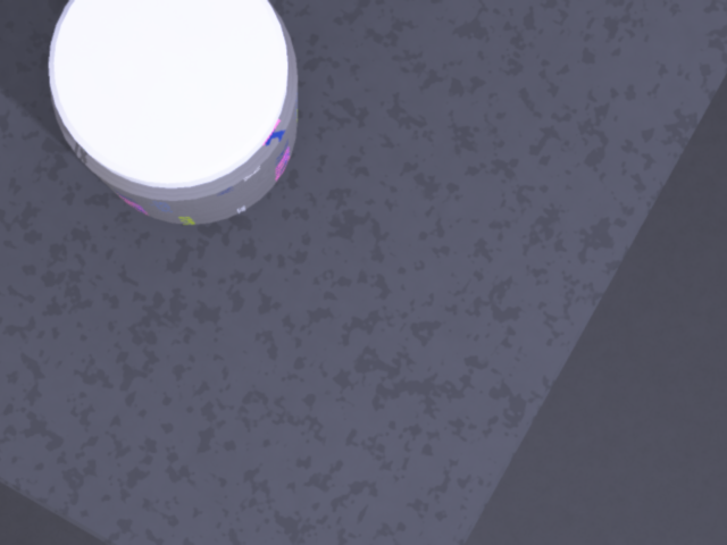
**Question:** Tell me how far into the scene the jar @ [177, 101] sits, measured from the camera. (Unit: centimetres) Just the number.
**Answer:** 38.7

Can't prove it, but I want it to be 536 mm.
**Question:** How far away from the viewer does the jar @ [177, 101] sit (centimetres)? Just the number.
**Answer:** 38.7

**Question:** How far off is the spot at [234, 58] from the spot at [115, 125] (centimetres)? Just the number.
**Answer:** 4.2

